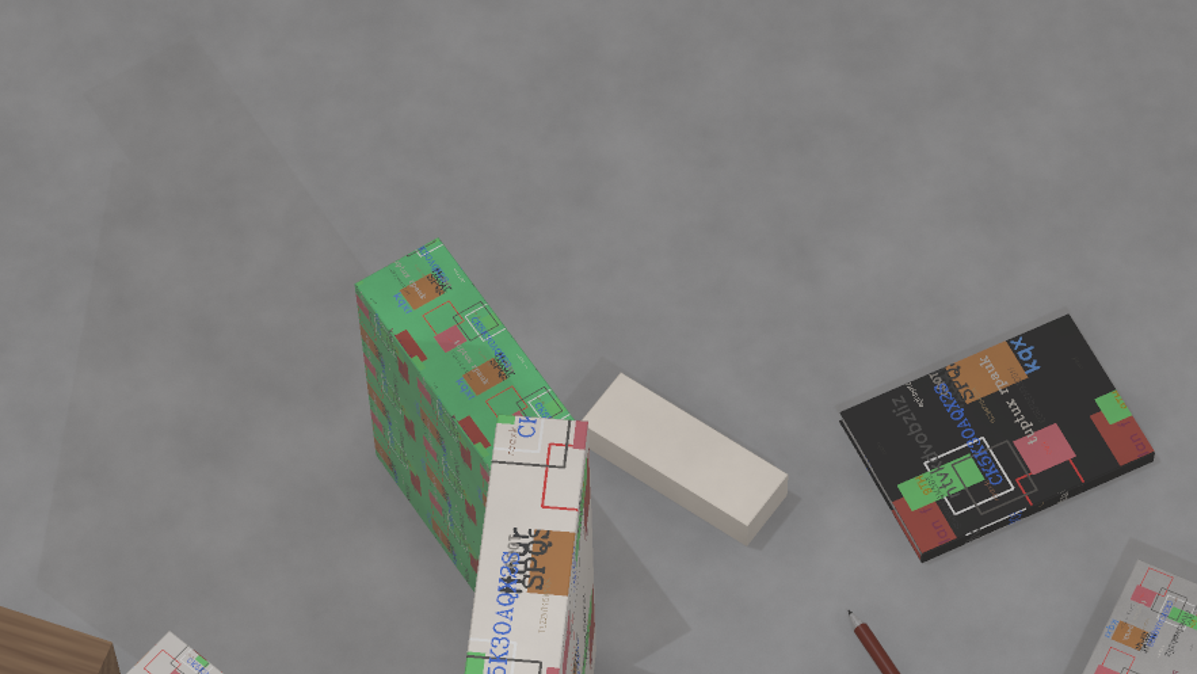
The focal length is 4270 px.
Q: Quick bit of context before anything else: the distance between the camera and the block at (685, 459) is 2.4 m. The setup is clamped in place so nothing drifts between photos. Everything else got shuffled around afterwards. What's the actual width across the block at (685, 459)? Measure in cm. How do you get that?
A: Distance = 240.0 cm (as stated)
Opposite edges: (662, 492), (704, 424)
Span in the image = √((704 - 662)² + (492 - 424)²) = 80 px
Real span = distance × span in the image / focal length = 240.0 × 80 / 4270 = 4.5 cm
